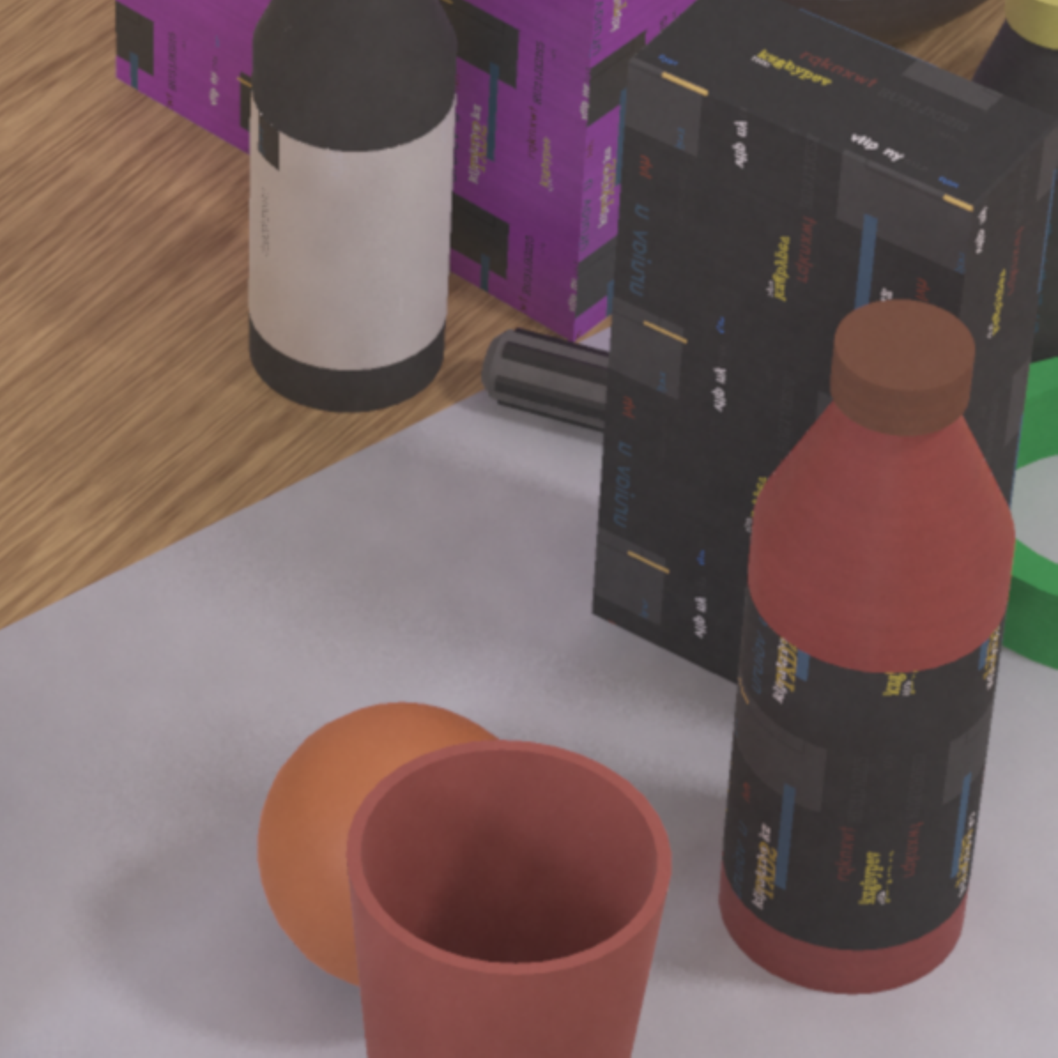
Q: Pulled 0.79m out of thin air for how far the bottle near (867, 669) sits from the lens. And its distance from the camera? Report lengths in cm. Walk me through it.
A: Actual size ≈ 5.7 cm
Edge pixels: (744, 630), (998, 663)
Size in the image = √((998 − 744)² + (663 − 630)²) = 256 px
Focal length ≈ 5550 px
Distance from the camera = focal length × actual size ÷ size in the image = 5550 × 5.7 ÷ 256 = 123.6 cm
